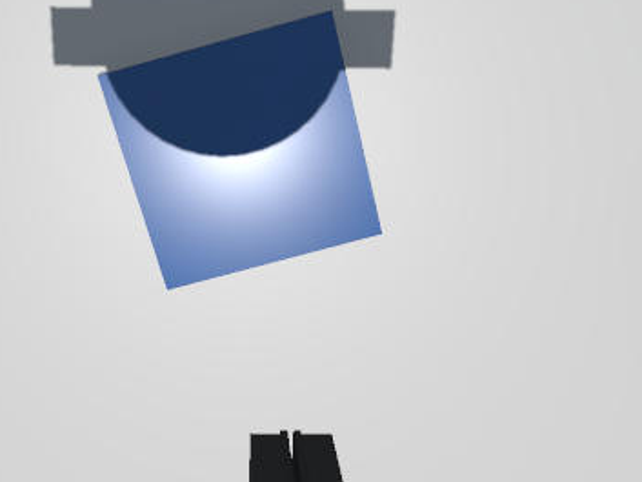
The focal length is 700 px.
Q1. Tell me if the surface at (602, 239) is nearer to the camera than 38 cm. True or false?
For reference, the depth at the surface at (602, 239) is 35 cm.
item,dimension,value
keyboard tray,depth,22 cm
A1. True

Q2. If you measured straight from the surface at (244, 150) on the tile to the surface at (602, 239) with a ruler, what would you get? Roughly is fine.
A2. 18 cm

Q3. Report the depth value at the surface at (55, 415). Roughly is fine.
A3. 34 cm

